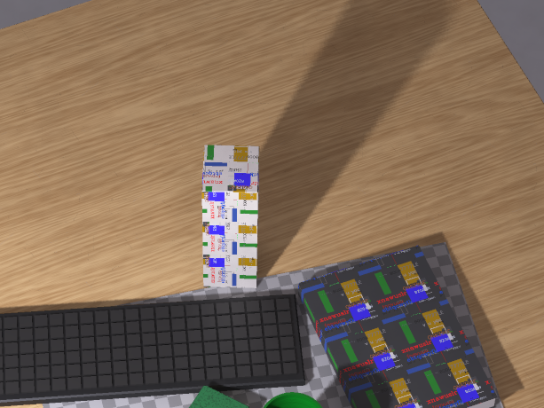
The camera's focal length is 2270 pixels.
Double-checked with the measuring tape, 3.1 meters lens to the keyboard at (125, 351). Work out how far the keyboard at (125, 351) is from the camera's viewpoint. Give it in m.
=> 3.1 meters
